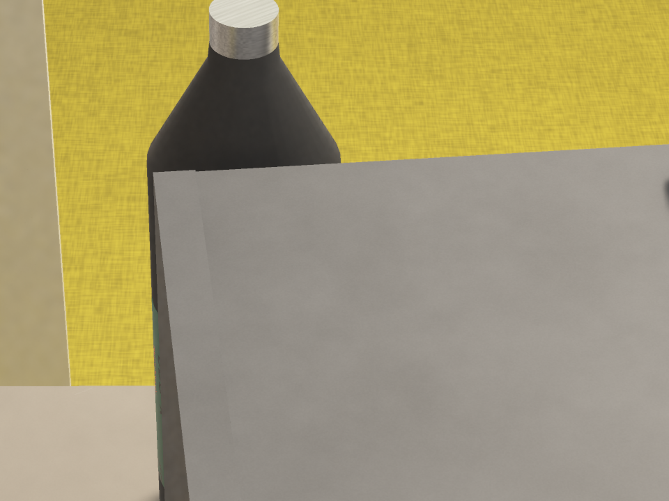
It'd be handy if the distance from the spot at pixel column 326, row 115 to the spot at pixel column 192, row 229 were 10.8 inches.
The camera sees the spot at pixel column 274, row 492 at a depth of 27.6 inches.
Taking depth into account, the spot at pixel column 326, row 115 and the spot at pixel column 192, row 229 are 82.3 inches apart.
